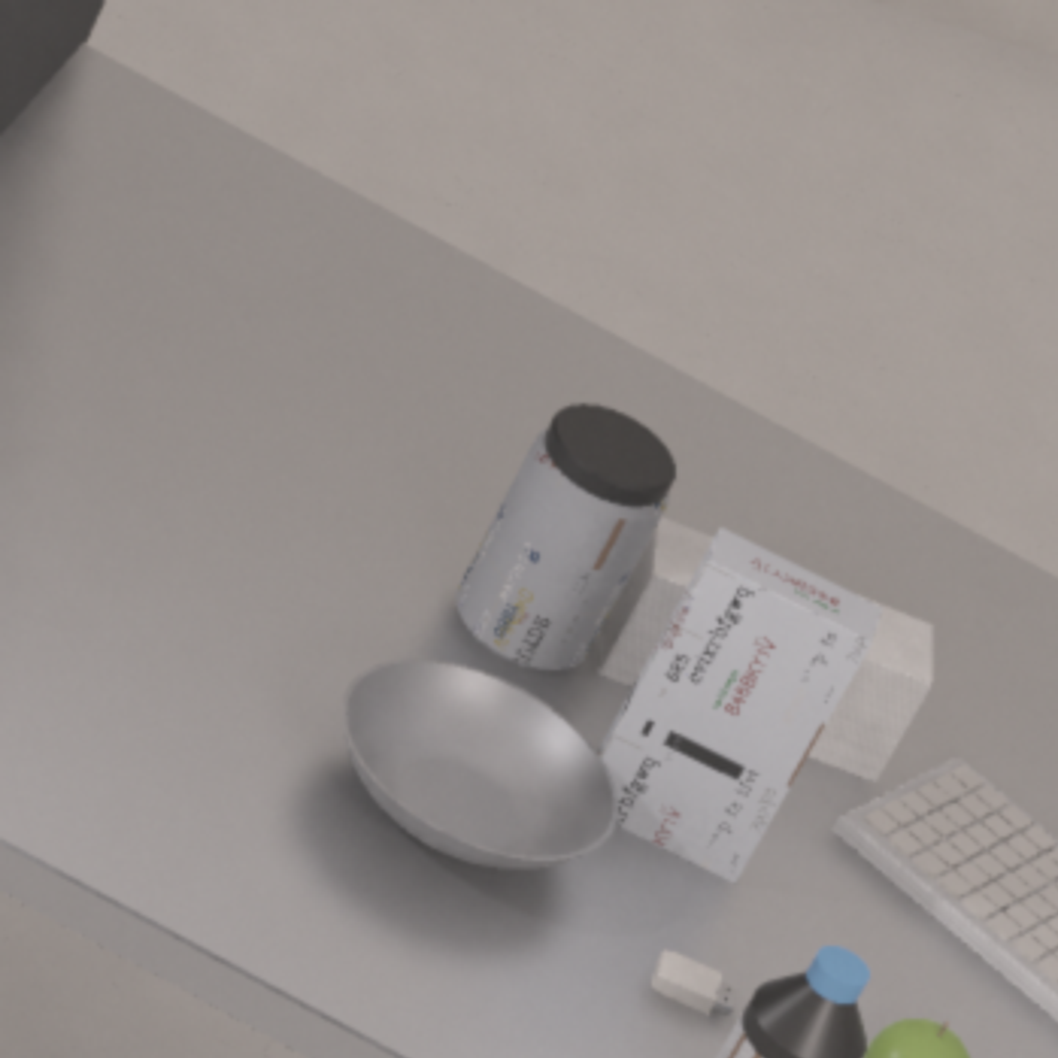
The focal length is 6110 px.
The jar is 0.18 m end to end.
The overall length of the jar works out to 0.18 m.
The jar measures 0.1 m across.
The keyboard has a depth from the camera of 4.11 m.
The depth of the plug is 3.87 m.
